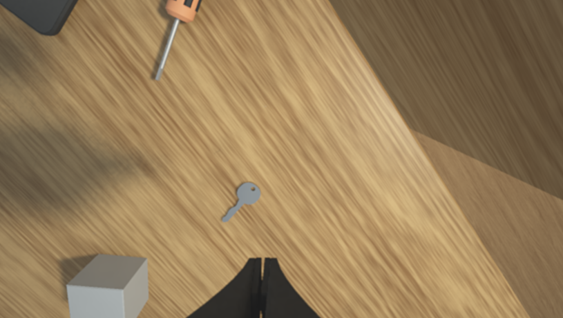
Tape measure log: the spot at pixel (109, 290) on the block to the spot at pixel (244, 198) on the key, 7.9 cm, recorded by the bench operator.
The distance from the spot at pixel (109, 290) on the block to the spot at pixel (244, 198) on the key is 7.9 cm.
